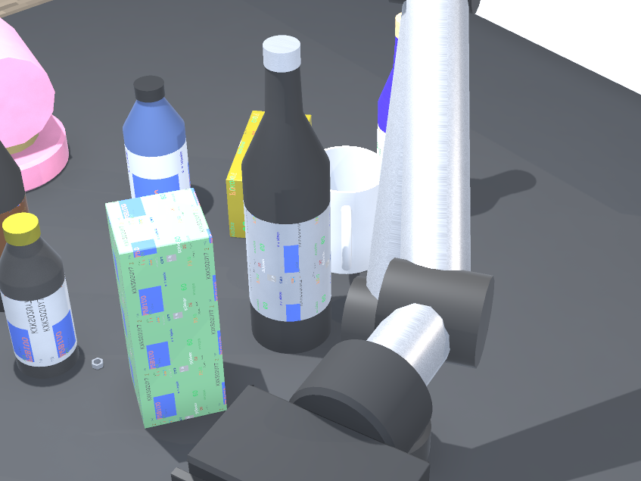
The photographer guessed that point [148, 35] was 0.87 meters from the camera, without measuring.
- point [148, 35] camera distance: 1.619 meters
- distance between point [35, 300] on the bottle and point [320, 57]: 0.638 meters
